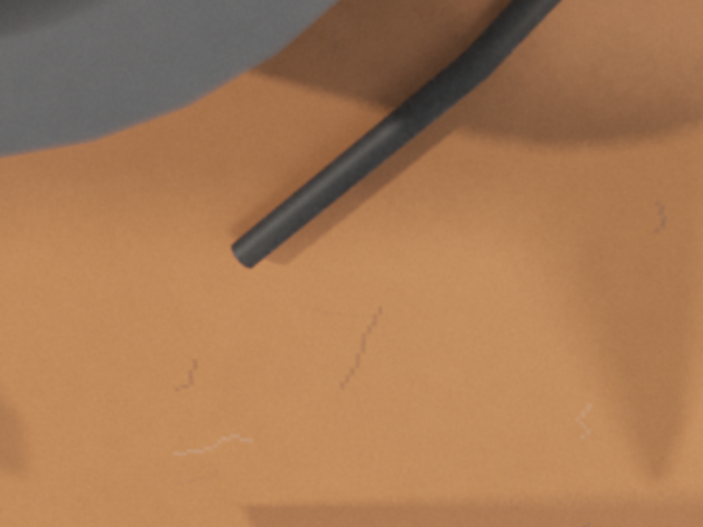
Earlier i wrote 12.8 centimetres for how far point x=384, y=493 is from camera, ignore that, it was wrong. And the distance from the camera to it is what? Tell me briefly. About 15 centimetres.
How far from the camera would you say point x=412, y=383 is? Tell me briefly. Somewhere near 13.9 centimetres.
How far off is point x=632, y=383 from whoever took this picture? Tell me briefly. I'd say 13.8 centimetres.
